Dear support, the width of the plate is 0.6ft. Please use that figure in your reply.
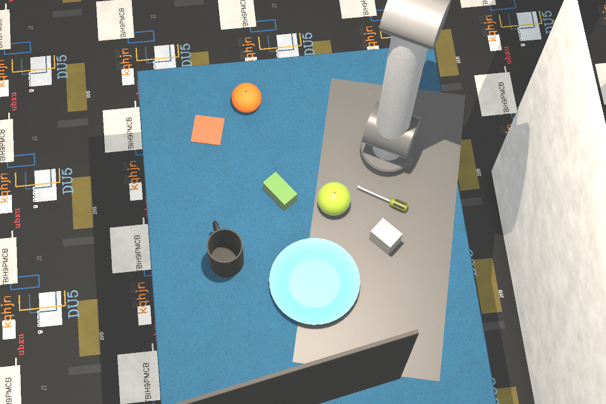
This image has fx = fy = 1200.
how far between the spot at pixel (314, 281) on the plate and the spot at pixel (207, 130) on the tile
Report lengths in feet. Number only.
1.3
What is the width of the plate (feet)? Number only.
0.6
